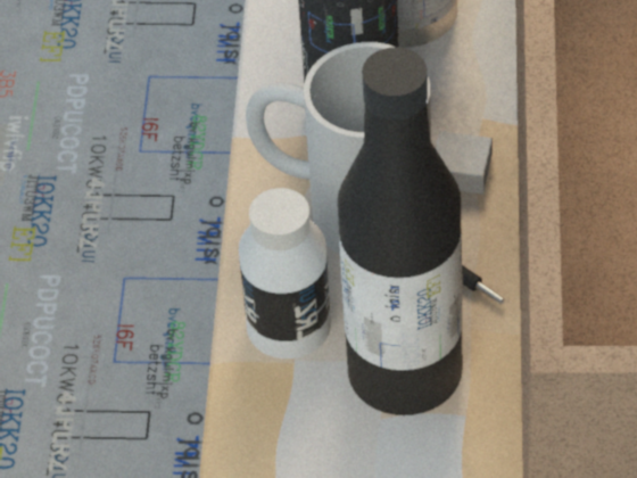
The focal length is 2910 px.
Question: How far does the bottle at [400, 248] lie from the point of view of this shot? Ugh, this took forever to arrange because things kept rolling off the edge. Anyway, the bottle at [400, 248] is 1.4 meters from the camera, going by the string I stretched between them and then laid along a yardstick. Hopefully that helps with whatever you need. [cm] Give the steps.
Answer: Distance ≈ 140.0 cm, as given
No estimate is needed, so the answer is 140.0 cm.
